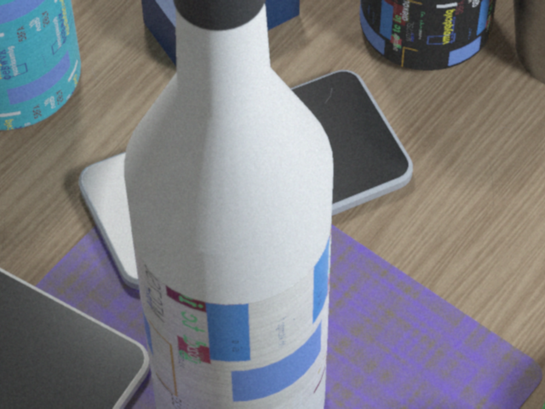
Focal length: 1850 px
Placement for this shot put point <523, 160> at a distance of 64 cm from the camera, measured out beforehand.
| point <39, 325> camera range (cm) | 59.9 |
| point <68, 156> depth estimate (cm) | 64.3 |
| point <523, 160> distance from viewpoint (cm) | 64 |
